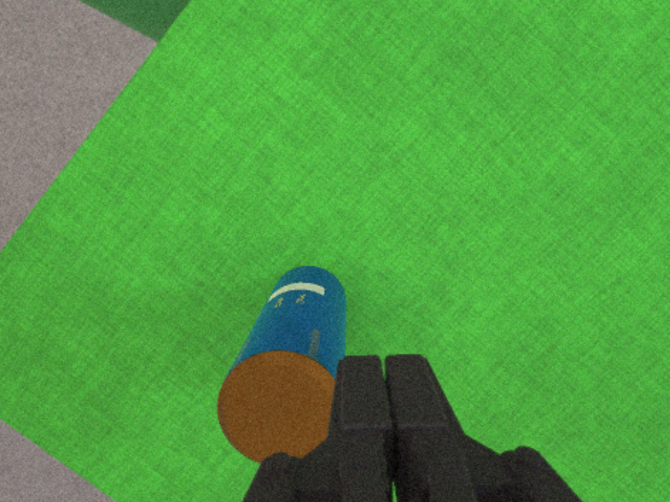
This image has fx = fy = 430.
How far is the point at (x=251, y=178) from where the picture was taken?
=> Maybe 294 mm.
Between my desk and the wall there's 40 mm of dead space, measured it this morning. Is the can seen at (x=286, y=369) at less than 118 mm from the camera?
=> nope
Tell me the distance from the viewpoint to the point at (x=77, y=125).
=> Approximately 1149 mm.
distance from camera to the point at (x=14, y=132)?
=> About 1160 mm.
